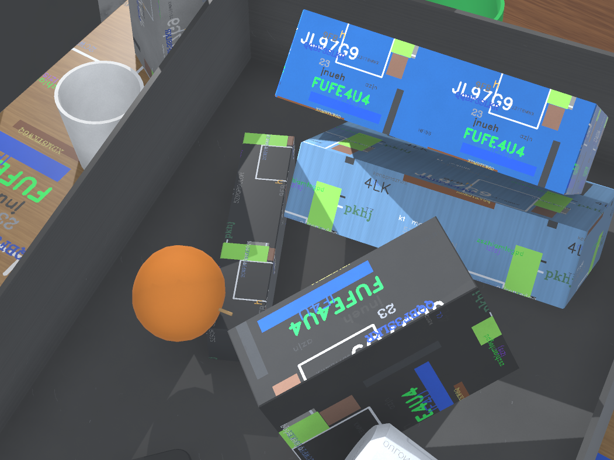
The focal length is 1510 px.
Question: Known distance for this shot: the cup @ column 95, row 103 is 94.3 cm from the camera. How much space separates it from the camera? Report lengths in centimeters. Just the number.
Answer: 94.3

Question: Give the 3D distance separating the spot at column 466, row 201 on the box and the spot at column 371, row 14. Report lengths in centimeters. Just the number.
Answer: 18.8

